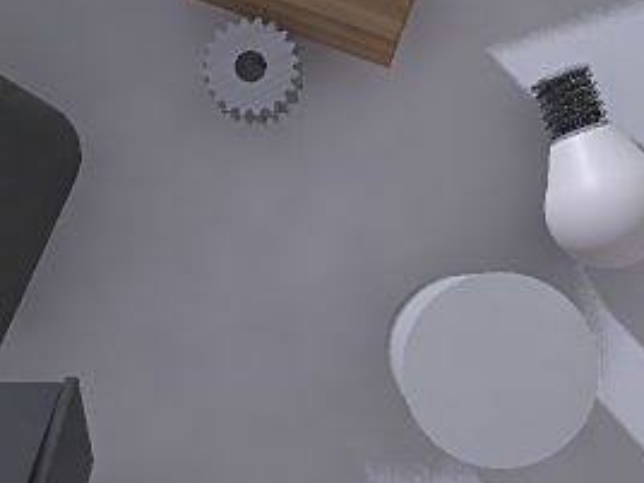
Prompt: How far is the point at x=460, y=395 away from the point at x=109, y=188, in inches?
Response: It's about 4.2 inches.

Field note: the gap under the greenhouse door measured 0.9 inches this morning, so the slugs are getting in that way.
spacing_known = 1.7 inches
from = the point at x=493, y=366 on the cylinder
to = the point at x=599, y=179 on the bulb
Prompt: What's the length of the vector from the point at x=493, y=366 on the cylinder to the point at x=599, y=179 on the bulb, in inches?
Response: Straight line: 1.7 inches.

